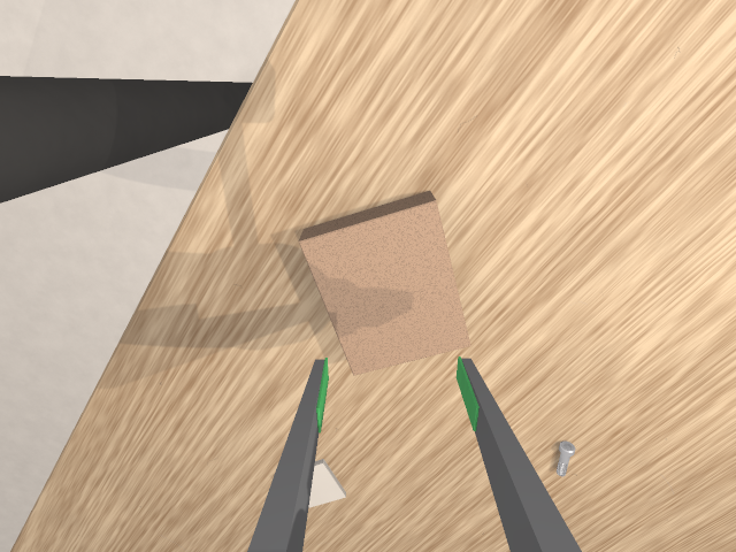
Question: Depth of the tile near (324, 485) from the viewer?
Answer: About 36.6 cm

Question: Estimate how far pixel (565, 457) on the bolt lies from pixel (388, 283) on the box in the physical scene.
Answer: About 23.9 cm

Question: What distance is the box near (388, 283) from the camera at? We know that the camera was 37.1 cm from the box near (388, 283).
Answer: 37.1 cm

